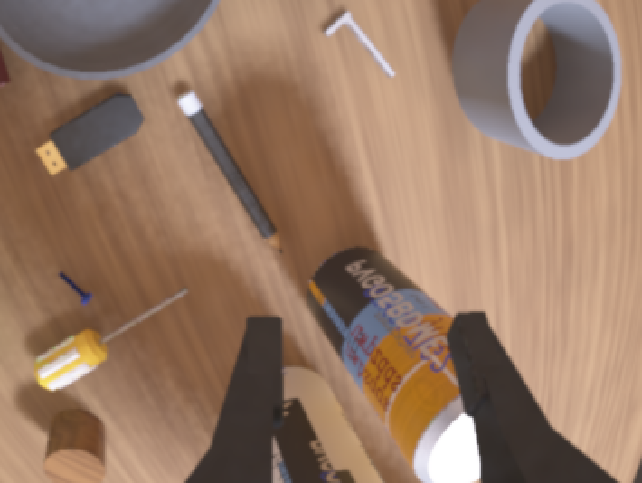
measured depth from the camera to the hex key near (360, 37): 23.2 cm
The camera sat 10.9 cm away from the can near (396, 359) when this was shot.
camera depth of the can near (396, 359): 10.9 cm
